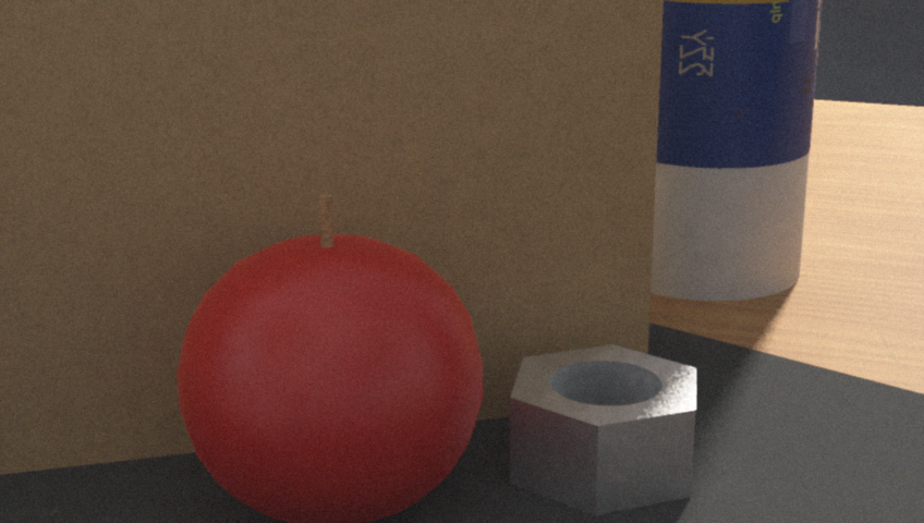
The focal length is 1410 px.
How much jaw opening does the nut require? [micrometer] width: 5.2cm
It's 5.2cm, as stated.
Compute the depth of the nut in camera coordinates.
It's 38.7cm away.
